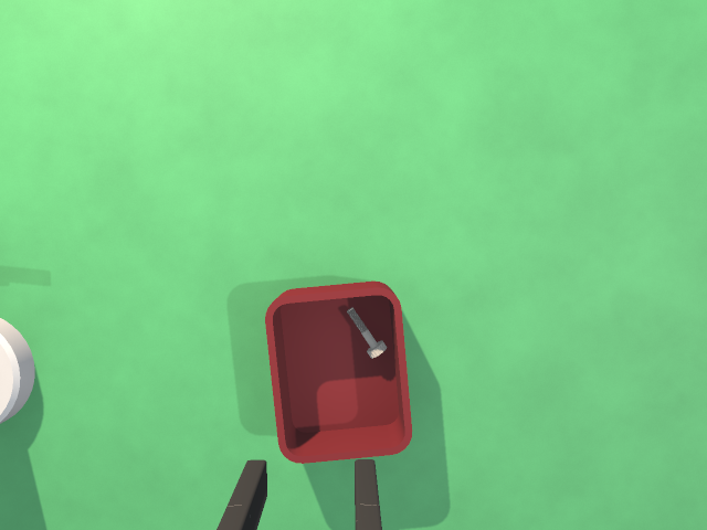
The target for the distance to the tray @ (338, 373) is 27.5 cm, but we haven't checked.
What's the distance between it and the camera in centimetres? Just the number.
37.6
